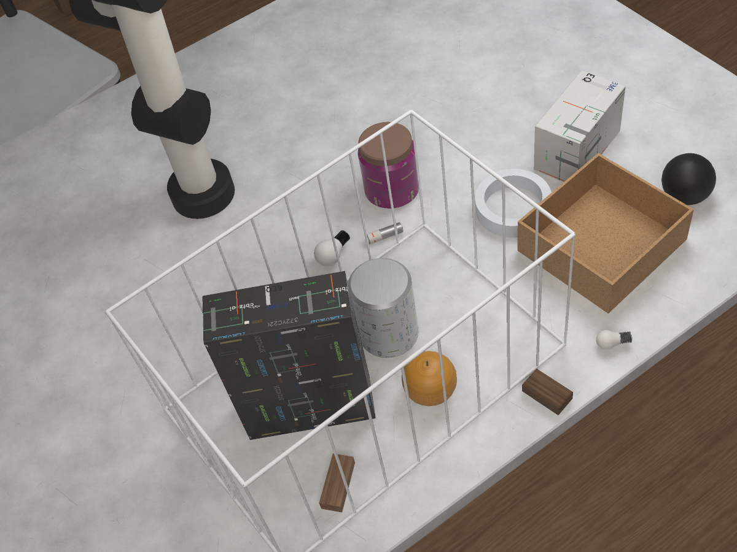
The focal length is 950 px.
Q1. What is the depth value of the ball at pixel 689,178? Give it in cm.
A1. 118.7

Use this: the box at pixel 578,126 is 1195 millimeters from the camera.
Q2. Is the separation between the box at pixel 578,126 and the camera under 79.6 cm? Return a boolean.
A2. false

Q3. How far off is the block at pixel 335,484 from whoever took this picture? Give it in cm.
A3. 101.4

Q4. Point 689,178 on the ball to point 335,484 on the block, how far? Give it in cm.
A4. 56.4

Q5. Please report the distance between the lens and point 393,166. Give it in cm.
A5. 119.4

